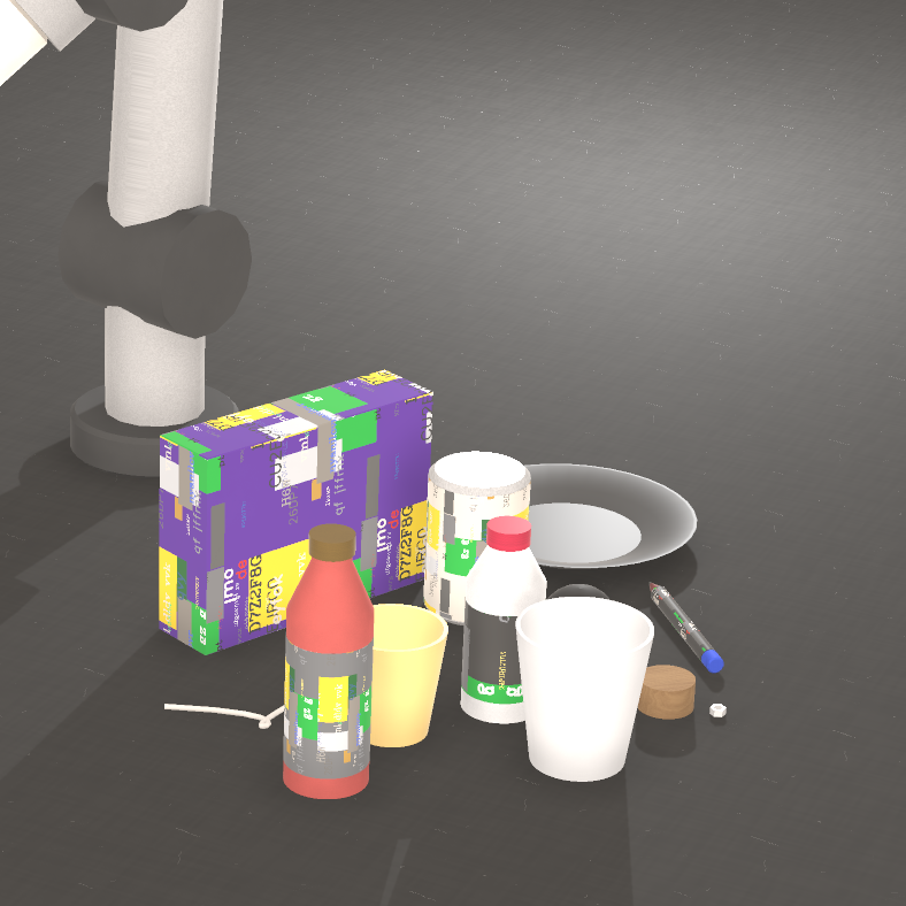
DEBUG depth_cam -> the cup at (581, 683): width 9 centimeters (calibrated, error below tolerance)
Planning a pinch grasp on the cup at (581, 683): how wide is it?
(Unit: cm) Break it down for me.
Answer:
Actual size ≈ 9.0 cm (as stated)
Answer: 9.0 cm
